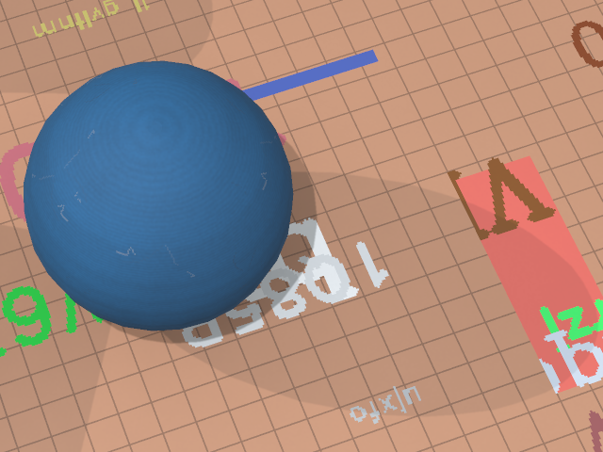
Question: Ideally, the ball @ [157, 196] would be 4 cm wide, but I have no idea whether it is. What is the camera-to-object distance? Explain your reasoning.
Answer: Actual size: about 5.9 cm
Opposite edges: (24, 196), (292, 196)
Size in the image = 292 - 24 = 268 px
Focal length: about 1750 px
Depth = focal length * actual size / size in the image = 1750 * 5.9 / 268 = 38.5 cm
